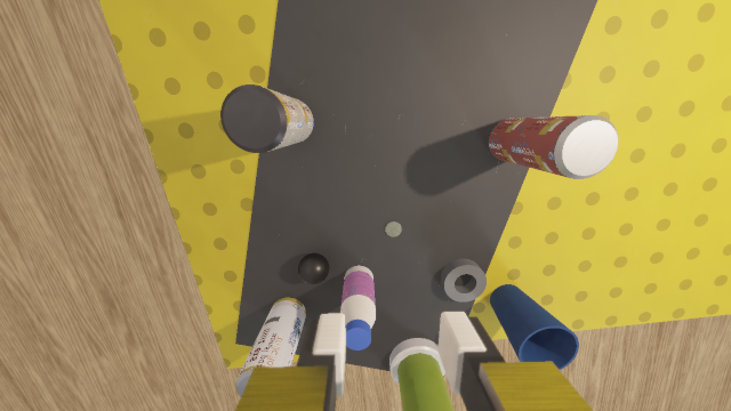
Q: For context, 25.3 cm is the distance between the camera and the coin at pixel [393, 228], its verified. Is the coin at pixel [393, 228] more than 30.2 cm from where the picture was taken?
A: No
